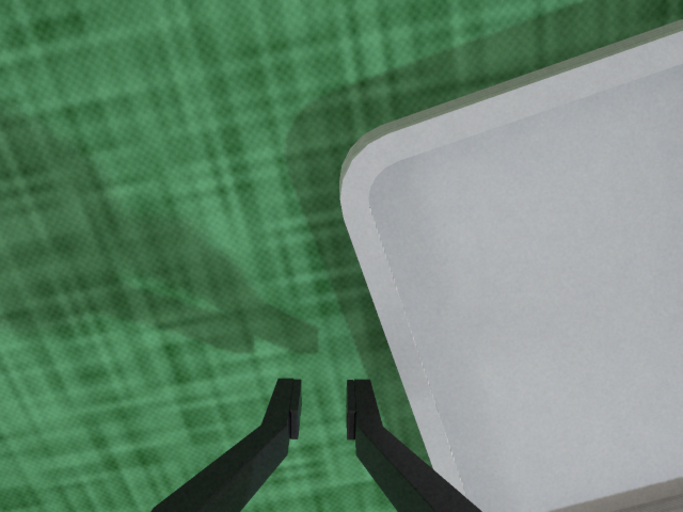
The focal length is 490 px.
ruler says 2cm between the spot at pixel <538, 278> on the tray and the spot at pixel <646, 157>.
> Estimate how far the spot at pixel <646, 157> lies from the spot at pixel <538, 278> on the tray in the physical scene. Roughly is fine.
2cm
